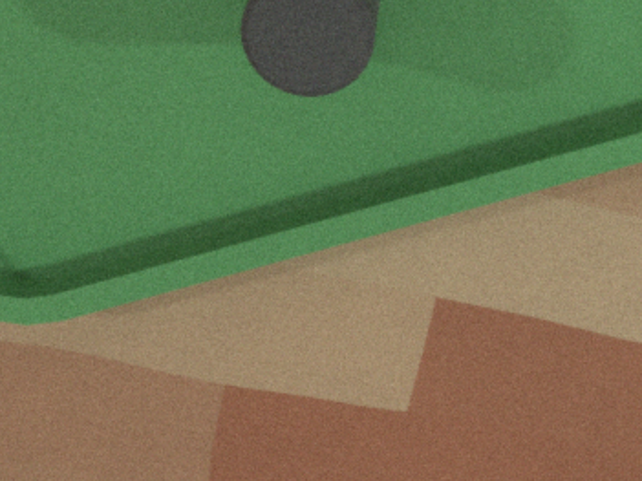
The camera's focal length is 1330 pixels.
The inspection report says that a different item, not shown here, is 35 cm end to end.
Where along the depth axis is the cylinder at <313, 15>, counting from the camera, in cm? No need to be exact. Around 24 cm
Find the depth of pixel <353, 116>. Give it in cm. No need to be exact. Around 28 cm
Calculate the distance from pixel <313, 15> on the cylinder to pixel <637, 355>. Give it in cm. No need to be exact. Around 12 cm
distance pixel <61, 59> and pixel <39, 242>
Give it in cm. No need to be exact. Around 4 cm
